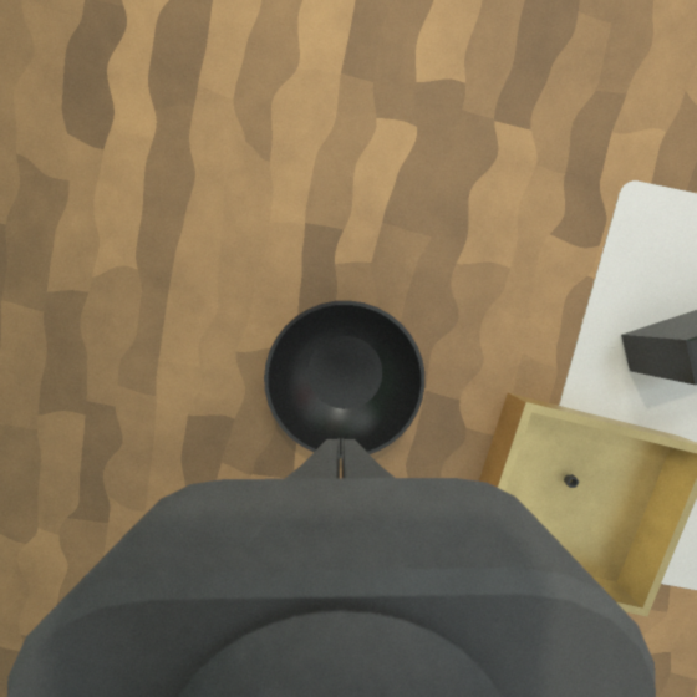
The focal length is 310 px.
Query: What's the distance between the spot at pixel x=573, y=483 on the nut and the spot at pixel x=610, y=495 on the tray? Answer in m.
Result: 0.039 meters
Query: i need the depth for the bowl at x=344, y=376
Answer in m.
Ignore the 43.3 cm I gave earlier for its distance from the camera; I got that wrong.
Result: 0.263 meters
